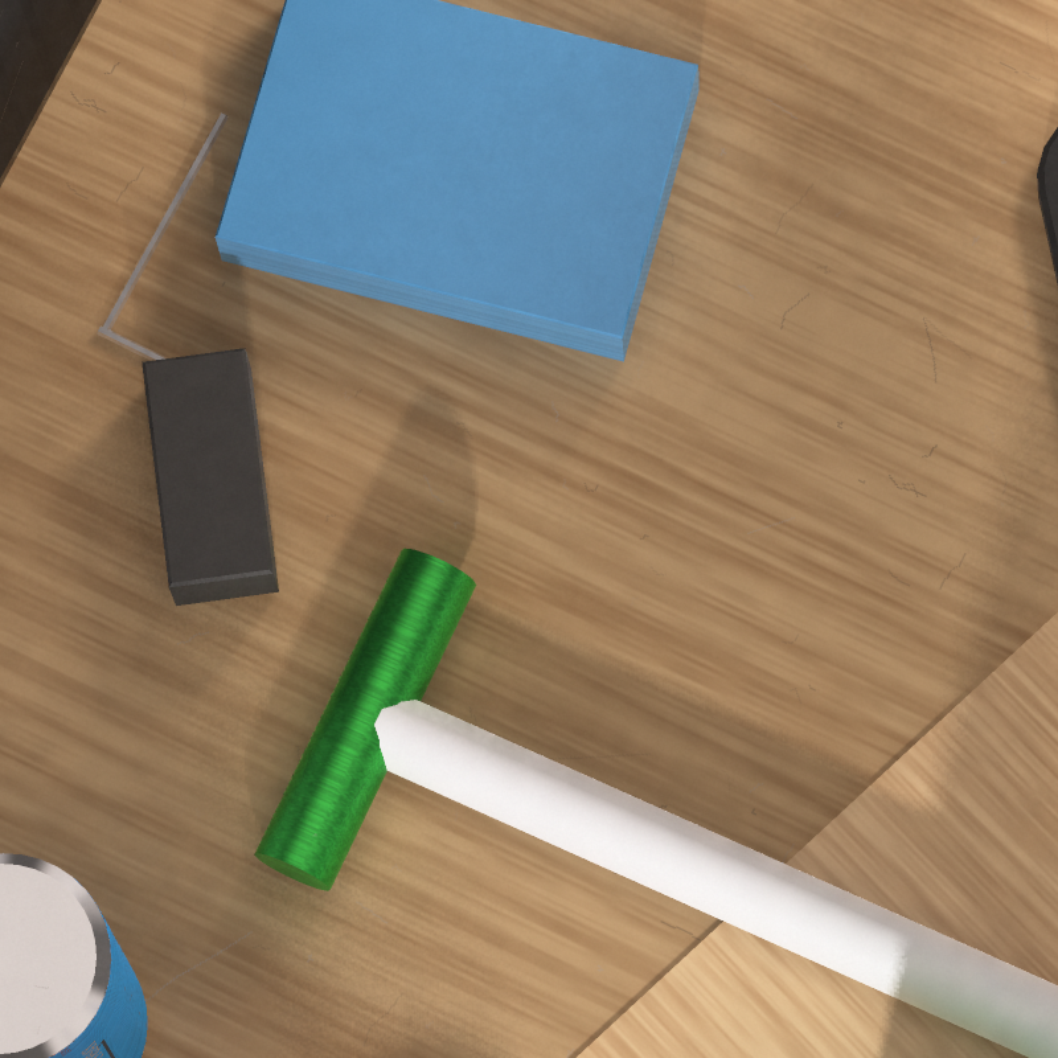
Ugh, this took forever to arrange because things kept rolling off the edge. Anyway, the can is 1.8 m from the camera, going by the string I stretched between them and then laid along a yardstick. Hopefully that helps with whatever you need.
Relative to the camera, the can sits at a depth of 1.8 m.
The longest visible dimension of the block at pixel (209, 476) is 0.08 m.
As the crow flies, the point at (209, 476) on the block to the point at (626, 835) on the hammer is 0.18 m.
